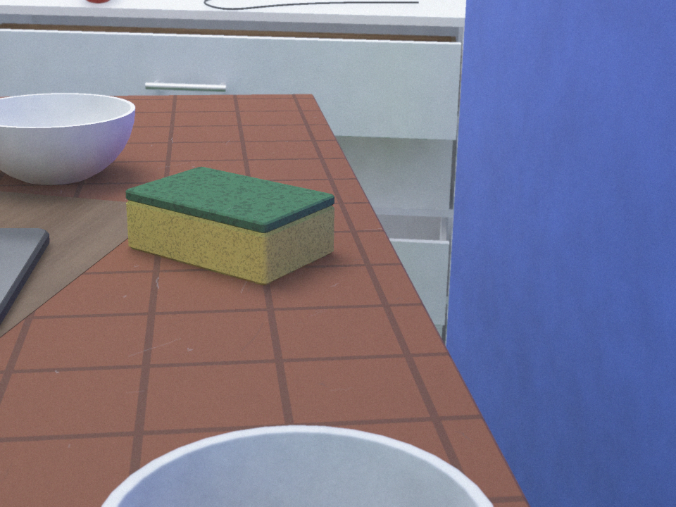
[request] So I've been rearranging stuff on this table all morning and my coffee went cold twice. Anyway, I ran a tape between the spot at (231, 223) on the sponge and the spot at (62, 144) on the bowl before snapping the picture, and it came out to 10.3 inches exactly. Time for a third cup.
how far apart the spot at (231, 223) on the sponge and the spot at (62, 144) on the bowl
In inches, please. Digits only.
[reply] 10.3
